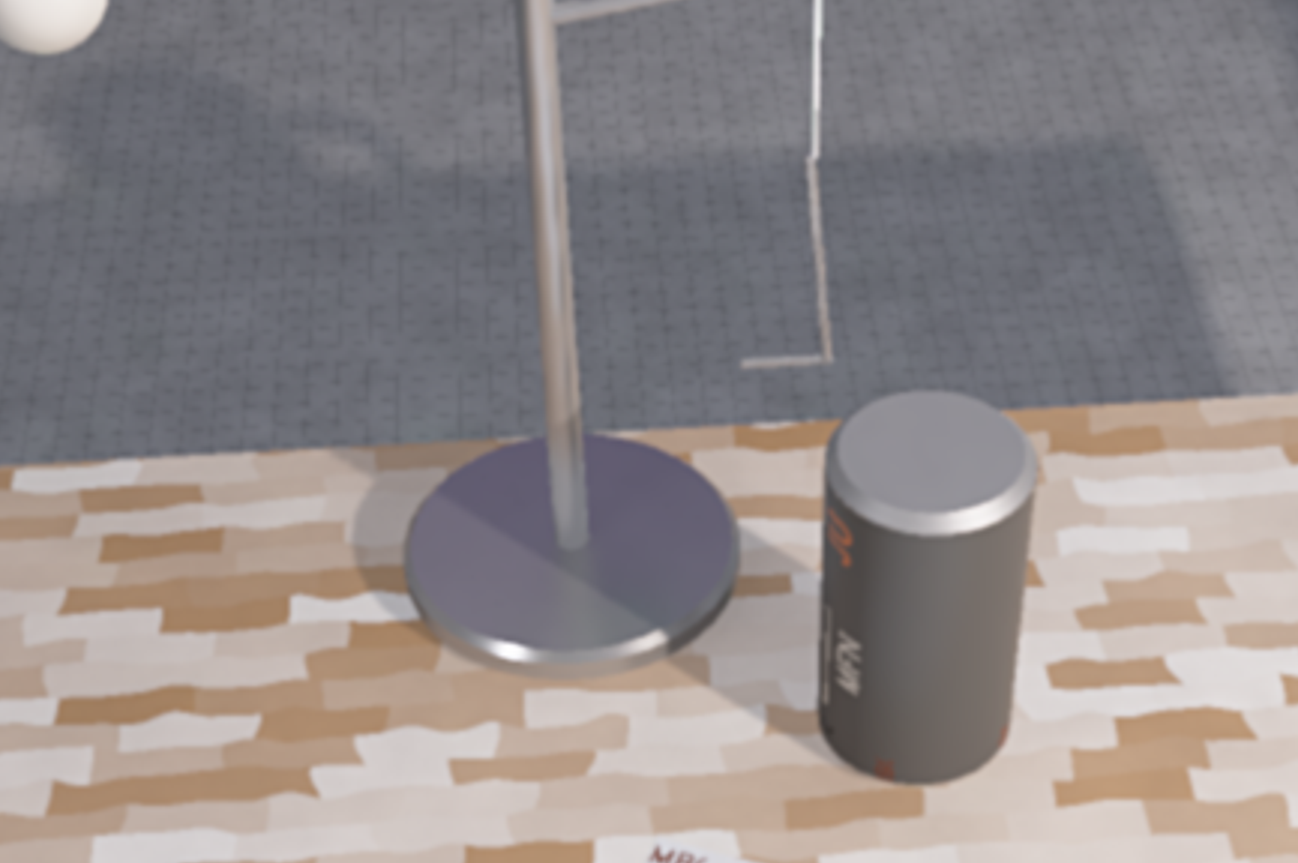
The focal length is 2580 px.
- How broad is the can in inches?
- The can: about 2.5 inches.
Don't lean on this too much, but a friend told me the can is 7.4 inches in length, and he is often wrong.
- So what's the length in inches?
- I make the can about 5.2 inches.
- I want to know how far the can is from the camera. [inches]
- Close to 31.1 inches.
